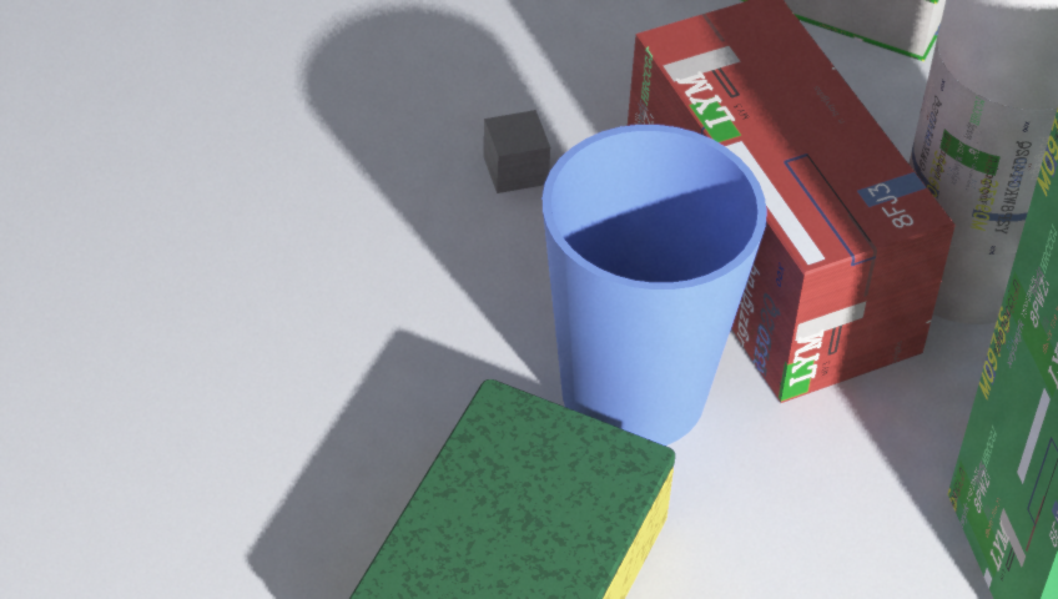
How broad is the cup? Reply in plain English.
Something like 69 mm.
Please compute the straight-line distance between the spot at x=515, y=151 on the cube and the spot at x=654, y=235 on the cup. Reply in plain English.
I get 94 mm.
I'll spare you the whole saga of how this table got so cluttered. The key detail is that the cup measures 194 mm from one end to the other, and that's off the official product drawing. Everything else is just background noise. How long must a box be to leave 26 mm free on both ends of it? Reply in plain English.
Going by the figure you gave, it's 246 mm.
